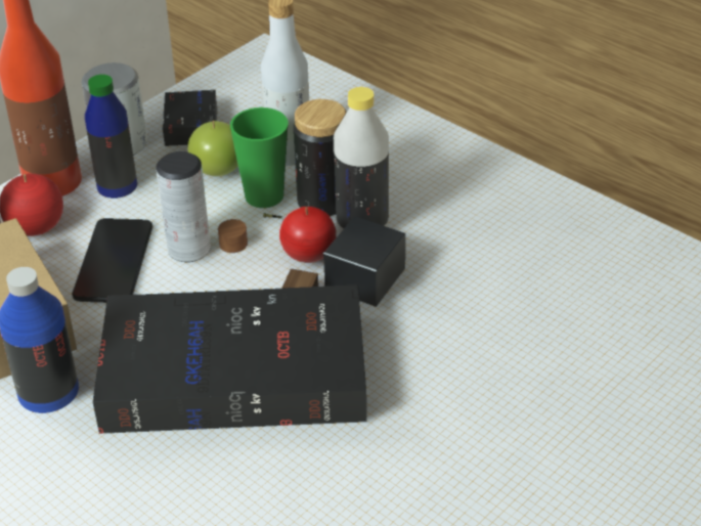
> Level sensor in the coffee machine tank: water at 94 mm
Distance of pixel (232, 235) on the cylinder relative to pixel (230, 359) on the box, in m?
In the real scene, pixel (230, 359) on the box and pixel (232, 235) on the cylinder are separated by 0.23m, point to point.
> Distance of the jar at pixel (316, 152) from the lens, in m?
Measured from the camera, the jar at pixel (316, 152) is 1.57m away.
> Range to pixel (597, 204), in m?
Along the camera's viewing axis, pixel (597, 204) is 1.66m out.
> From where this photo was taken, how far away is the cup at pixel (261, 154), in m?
The cup at pixel (261, 154) sits 1.59m from the camera.
